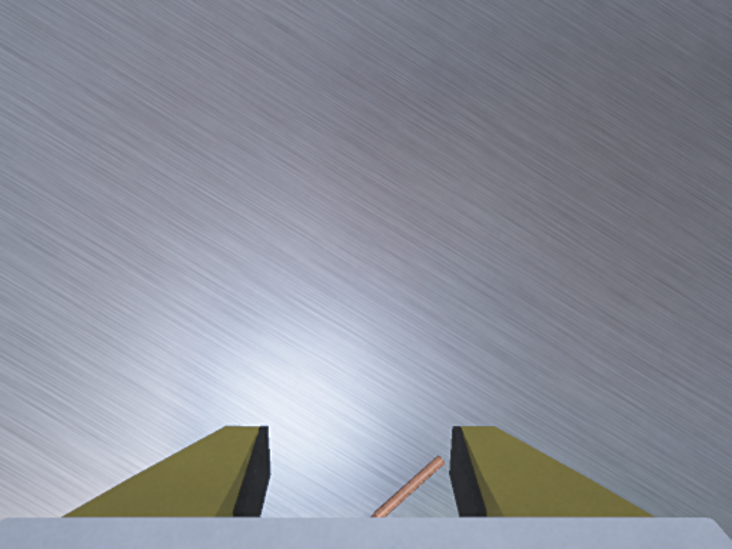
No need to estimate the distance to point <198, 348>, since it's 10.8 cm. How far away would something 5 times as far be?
54 cm.
